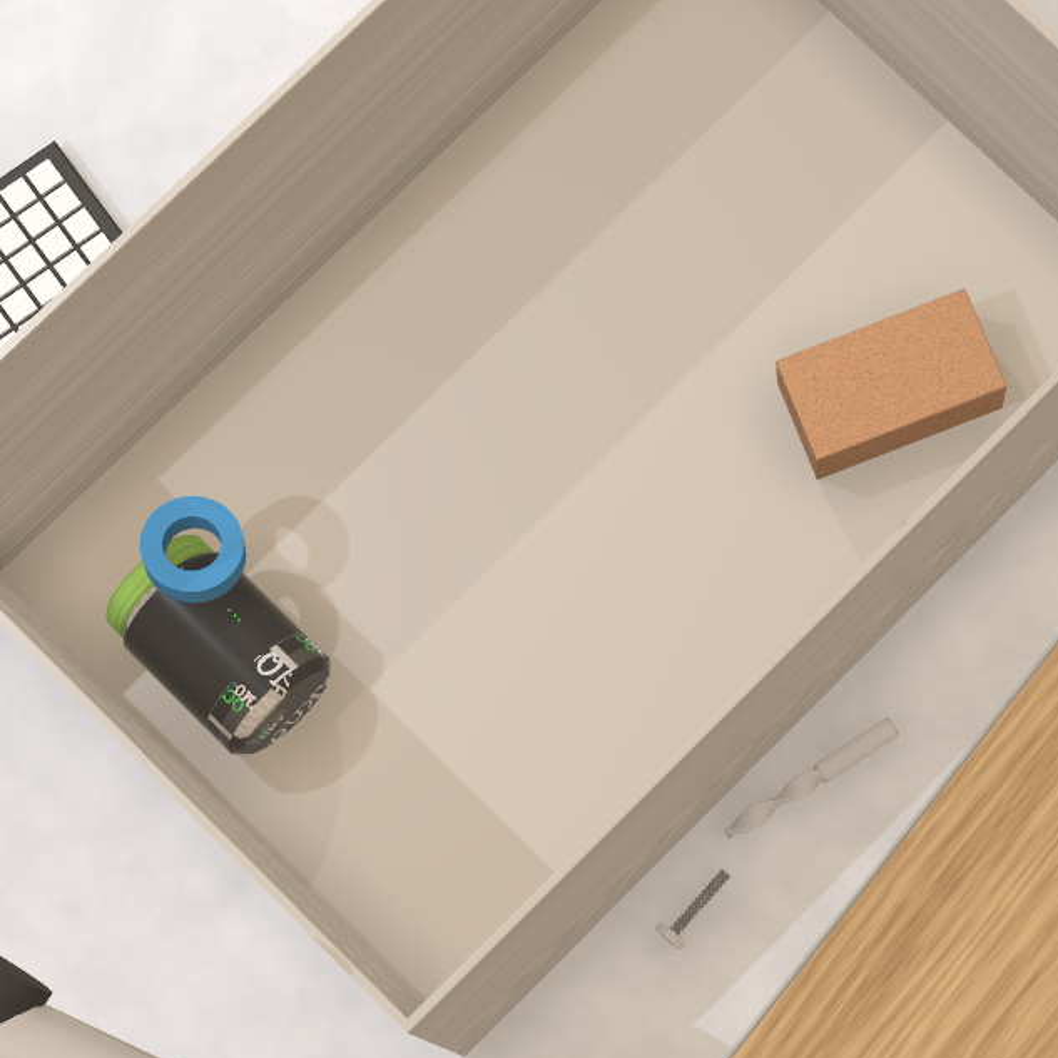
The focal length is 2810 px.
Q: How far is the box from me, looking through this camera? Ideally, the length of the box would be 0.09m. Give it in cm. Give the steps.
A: True span ≈ 12.1 cm
Opposite edges: (793, 421), (988, 345)
Apparent span = sqrt((988 - 793)^2 + (421 - 345)^2) = 209 px
Depth = focal length * true span / apparent span = 2810 * 12.1 / 209 = 162.7 cm
